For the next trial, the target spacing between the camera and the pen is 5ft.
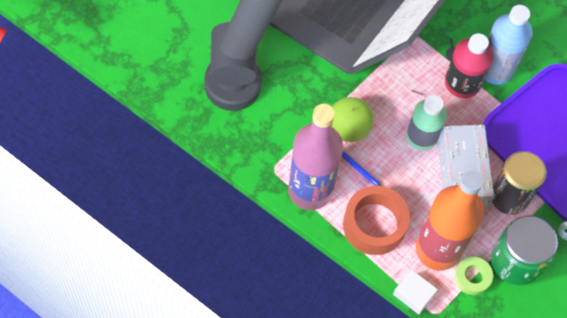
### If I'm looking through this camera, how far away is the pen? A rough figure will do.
7ft.

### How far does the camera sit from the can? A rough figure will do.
6ft.

